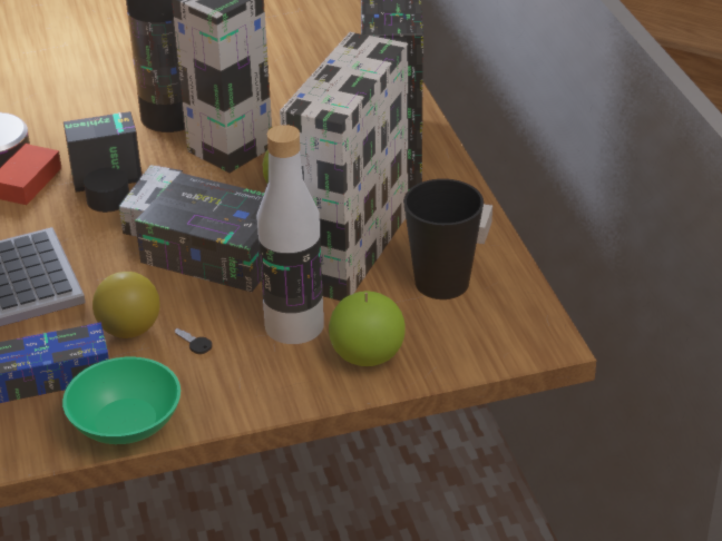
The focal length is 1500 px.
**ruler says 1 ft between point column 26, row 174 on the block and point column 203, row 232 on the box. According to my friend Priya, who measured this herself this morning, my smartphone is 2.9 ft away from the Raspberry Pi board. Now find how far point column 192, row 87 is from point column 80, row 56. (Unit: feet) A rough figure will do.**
1 ft

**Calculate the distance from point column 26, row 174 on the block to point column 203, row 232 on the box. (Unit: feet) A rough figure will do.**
1 ft

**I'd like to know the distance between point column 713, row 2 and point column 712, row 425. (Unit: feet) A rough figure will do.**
6 ft

